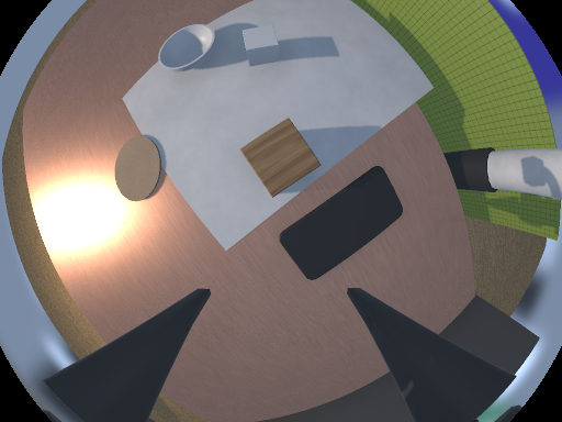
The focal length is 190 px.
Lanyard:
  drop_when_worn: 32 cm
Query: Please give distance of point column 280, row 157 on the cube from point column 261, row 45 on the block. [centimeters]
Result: Measured point to point, point column 280, row 157 on the cube and point column 261, row 45 on the block are 14.2 cm apart.
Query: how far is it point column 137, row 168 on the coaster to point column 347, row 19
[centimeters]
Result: Point column 137, row 168 on the coaster and point column 347, row 19 are 39.2 cm apart.
